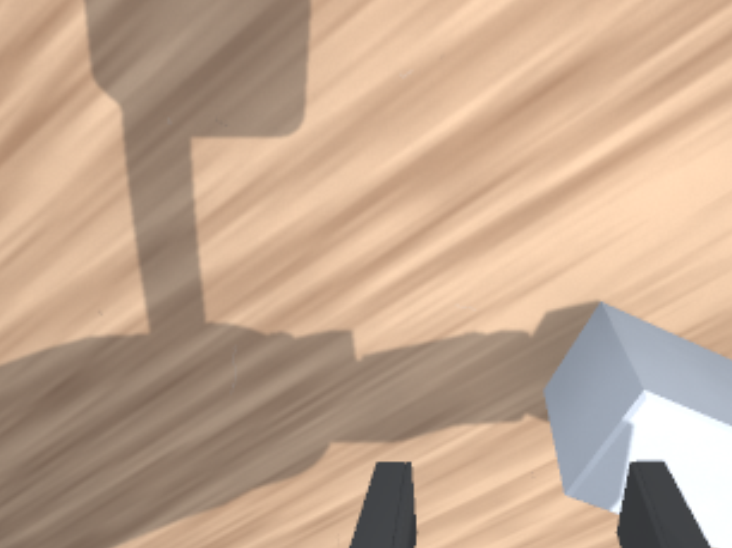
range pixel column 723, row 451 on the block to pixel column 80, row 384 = 20.4 cm
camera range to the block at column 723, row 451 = 11.1 cm
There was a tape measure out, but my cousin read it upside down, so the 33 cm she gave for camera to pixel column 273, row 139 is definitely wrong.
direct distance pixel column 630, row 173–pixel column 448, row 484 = 13 cm
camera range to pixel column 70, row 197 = 17.6 cm
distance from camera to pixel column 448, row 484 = 19.4 cm
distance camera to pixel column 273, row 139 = 15.7 cm
